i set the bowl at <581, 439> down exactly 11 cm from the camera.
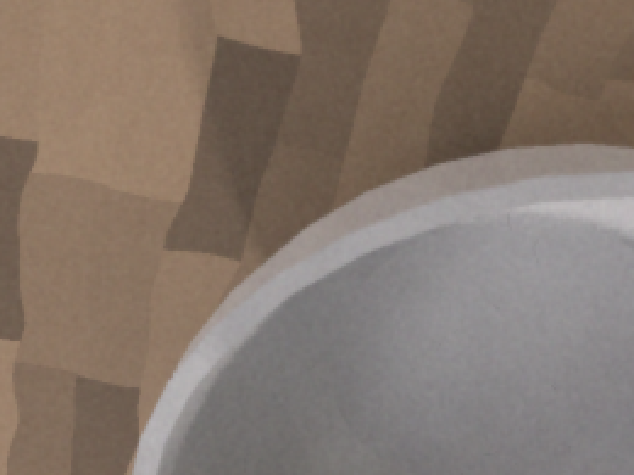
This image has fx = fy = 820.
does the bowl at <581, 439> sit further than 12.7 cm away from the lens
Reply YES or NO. NO.
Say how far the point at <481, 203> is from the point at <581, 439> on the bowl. About 6.3 cm.
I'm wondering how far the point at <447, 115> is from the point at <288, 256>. About 3.2 cm.
